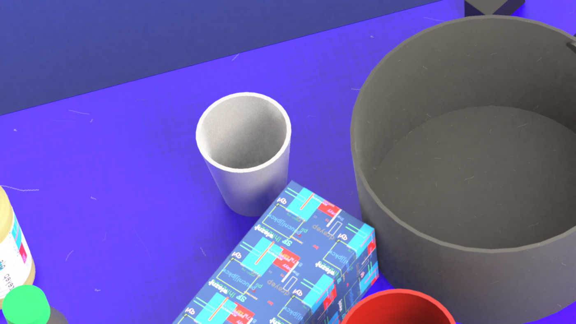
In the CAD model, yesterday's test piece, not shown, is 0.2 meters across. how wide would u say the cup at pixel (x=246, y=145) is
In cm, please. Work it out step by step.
Depth ≈ 141.2 cm
Edges: (210, 172), (290, 132)
Apparent size = sqrt((290 - 210)^2 + (172 - 132)^2) = 89 px
Focal length ≈ 1930 px
Physical size = depth * apparent size / focal length = 141.2 * 89 / 1930 = 6.5 cm
